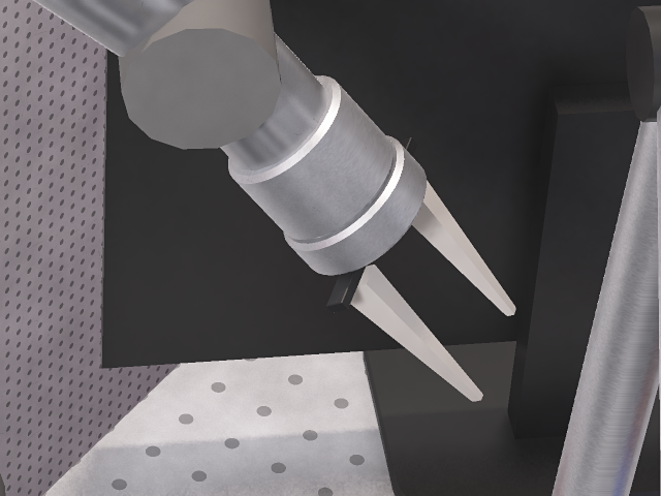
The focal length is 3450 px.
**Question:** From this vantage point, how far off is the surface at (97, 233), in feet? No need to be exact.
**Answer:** 9 feet

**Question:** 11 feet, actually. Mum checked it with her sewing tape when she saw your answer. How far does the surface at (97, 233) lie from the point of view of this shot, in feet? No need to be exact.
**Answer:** 11 feet

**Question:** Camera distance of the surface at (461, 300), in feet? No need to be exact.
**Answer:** 9 feet

